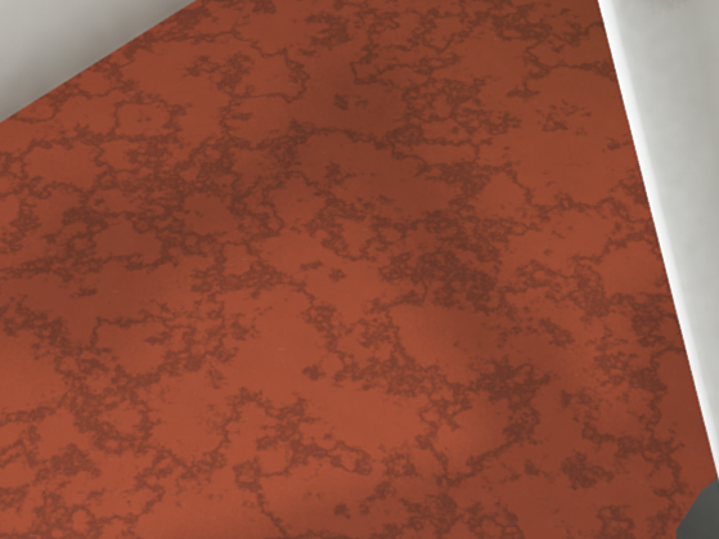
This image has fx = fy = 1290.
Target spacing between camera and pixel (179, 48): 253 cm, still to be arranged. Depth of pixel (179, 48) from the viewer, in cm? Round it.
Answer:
187
